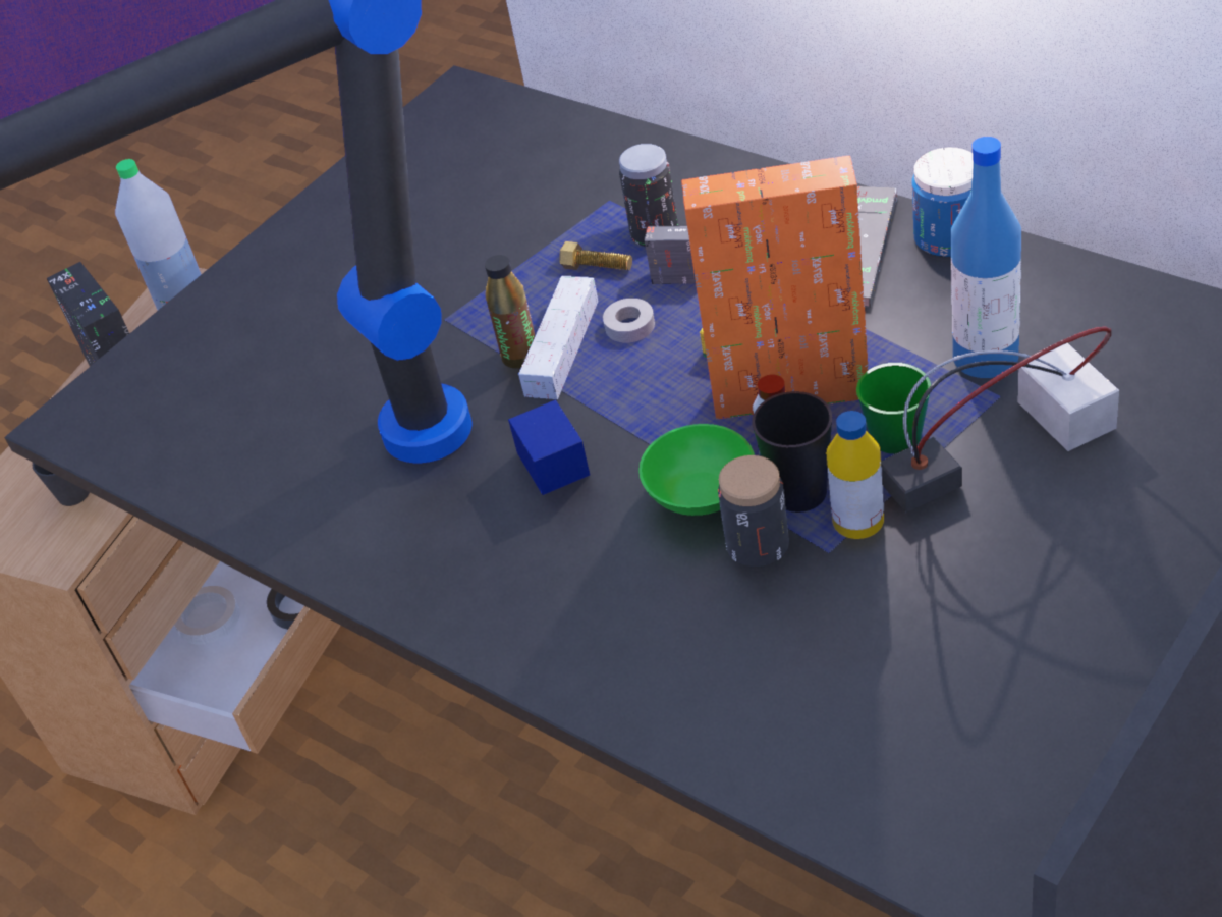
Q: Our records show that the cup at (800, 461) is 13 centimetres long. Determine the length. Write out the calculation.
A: True size = 13.0 cm (given)
So the length is 13.0 cm.
